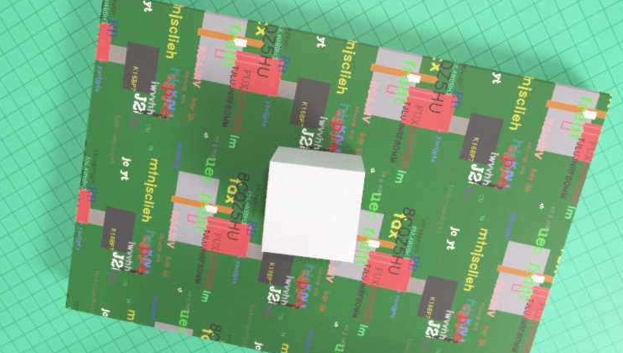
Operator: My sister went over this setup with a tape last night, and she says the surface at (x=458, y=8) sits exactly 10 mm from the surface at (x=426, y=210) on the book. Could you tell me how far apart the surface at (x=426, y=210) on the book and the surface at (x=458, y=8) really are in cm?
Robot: 10 mm can't be right. It looks like about 10 centimetres.
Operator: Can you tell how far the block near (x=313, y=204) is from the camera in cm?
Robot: about 25.4 centimetres
